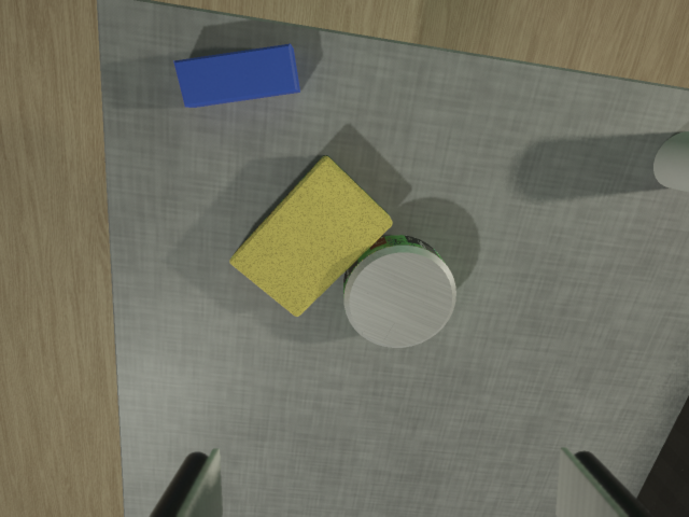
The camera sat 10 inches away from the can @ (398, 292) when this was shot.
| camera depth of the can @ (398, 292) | 10 inches |
